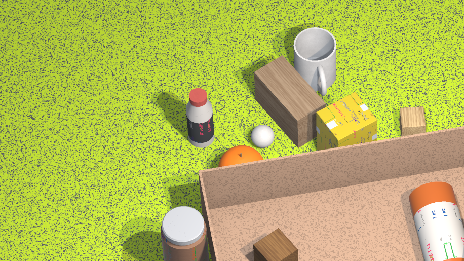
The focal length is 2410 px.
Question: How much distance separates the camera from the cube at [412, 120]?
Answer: 4.1 metres

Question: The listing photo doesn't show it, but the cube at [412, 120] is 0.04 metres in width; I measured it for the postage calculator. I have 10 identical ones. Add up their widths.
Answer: 0.4 metres

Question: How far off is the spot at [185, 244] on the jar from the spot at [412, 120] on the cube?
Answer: 0.46 metres

